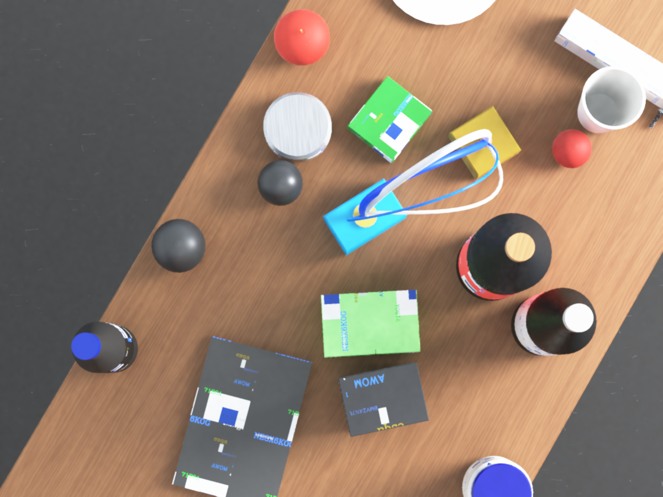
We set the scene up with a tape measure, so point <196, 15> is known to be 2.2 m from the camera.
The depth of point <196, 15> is 2.2 m.
